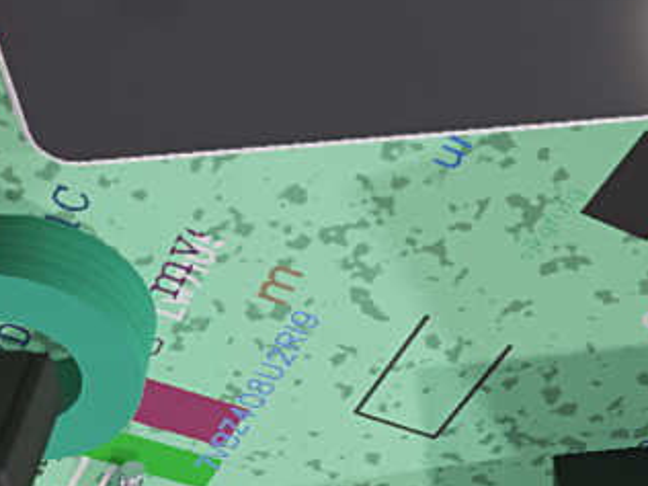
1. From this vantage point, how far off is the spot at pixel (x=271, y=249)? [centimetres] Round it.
21
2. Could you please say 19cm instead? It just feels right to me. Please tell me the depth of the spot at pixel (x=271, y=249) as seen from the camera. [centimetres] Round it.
21
